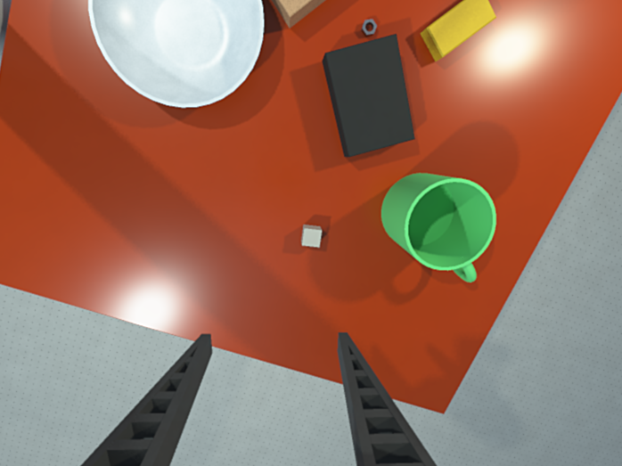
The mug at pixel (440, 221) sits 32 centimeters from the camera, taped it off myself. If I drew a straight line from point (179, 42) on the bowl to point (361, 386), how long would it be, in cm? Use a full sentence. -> In the real scene, point (179, 42) on the bowl and point (361, 386) are separated by 28.9 centimetres, point to point.
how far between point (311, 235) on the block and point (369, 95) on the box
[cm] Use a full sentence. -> Point (311, 235) on the block and point (369, 95) on the box are 12.7 centimetres apart.
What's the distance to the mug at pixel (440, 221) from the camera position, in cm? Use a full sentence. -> The mug at pixel (440, 221) is at a depth of 32 centimetres.
